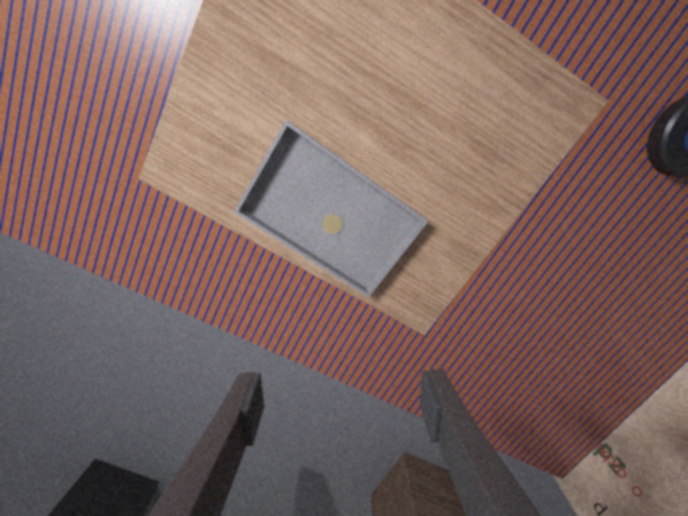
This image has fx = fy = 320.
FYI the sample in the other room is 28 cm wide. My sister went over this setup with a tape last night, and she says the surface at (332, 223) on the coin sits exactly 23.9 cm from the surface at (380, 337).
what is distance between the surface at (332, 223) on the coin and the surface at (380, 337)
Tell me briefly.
It comes to 23.9 cm.
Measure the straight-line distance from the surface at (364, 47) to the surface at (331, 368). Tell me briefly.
Straight line: 54.7 cm.
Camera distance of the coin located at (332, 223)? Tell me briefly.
52.2 cm.
